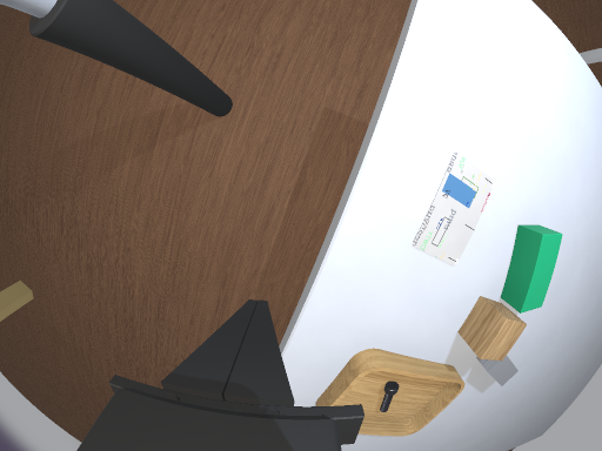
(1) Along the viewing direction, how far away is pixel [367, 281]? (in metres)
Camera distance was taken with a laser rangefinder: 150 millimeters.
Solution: 0.15
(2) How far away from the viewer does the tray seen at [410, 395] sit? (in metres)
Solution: 0.178
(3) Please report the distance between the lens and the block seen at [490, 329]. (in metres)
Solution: 0.132
